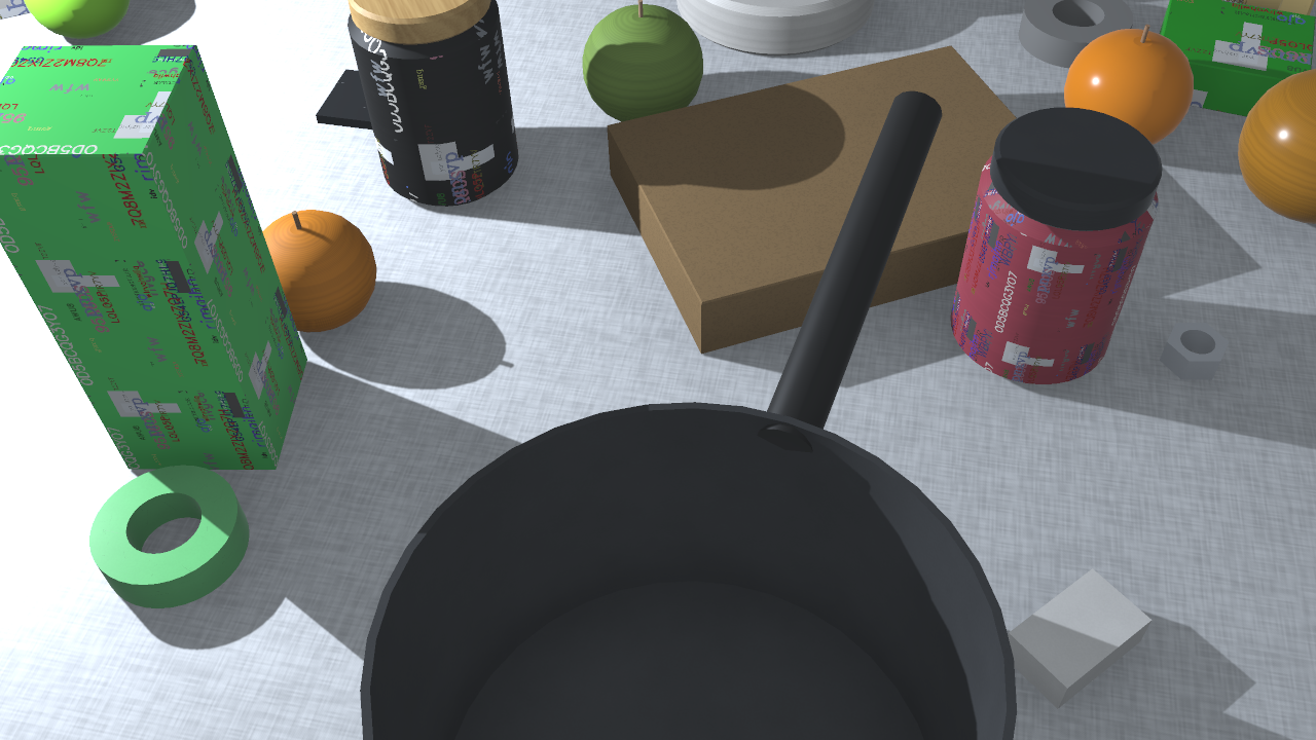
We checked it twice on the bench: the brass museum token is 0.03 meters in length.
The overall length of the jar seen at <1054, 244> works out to 0.13 meters.
